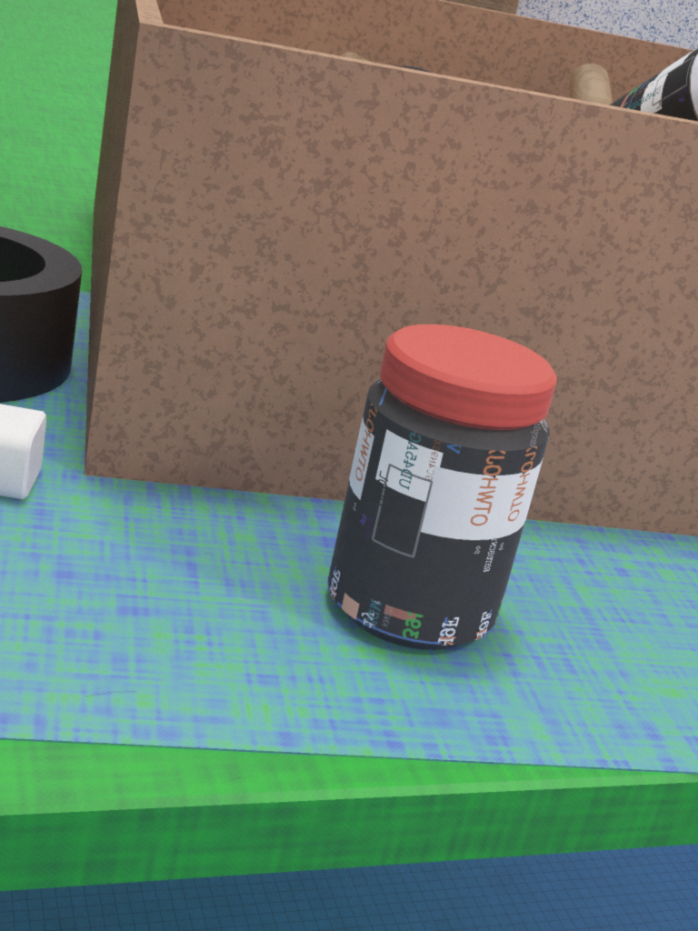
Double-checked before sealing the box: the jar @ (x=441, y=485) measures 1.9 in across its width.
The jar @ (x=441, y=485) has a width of 1.9 in.
